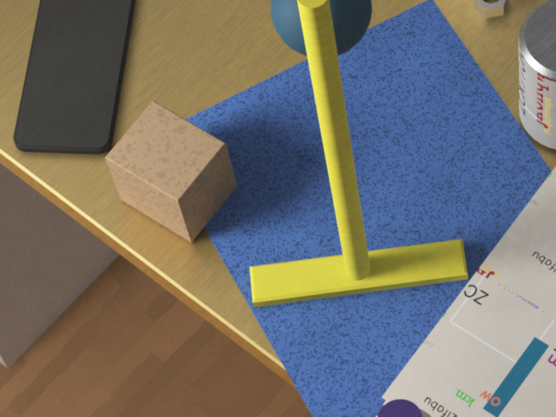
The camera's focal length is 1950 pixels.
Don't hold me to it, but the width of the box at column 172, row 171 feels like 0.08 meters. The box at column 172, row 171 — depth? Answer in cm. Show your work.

Actual span ~ 9.3 cm
Edges: (120, 139), (223, 202)
Span in pixels = sqrt((223 - 120)**2 + (202 - 139)**2) = 121 px
Distance from the camera = focal length * actual span / span in pixels = 1950 * 9.3 / 121 = 149.9 cm
